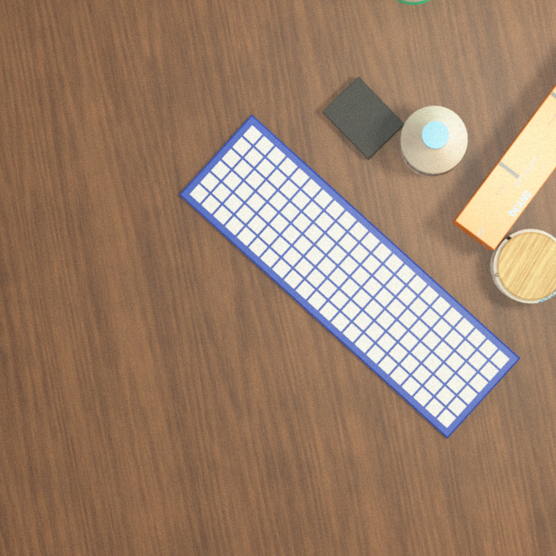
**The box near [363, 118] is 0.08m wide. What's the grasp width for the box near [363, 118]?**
0.08m

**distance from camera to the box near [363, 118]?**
3.35m

